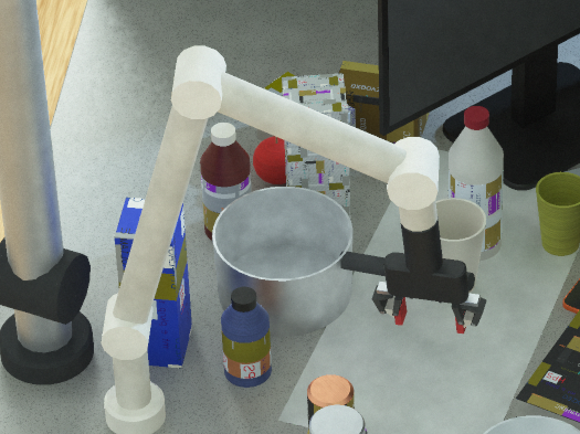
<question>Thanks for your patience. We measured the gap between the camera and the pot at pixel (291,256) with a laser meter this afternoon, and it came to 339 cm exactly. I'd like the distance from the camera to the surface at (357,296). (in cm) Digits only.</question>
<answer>334</answer>
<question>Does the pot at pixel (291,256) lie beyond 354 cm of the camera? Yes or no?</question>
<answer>no</answer>
